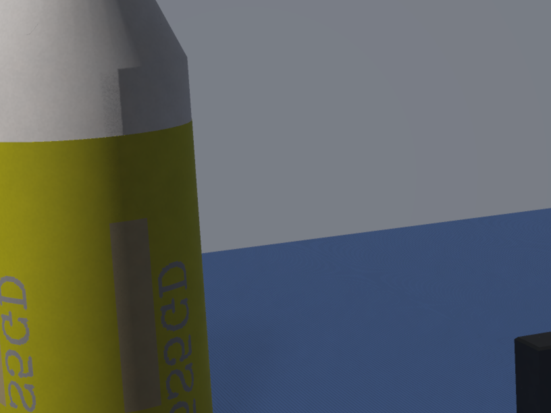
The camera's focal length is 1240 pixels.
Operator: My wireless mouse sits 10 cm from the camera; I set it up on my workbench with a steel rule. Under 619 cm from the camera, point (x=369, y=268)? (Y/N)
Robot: Y
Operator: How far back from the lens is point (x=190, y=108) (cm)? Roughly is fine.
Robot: 31 cm
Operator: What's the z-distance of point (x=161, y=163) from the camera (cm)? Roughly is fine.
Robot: 29 cm
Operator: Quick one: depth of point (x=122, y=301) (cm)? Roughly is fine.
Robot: 29 cm
